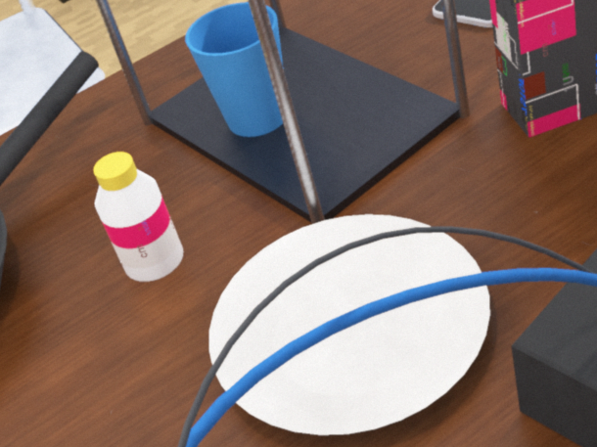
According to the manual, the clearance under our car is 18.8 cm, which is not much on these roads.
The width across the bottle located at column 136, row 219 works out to 4.8 cm.
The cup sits 85.5 cm from the camera.
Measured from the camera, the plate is 70.4 cm away.
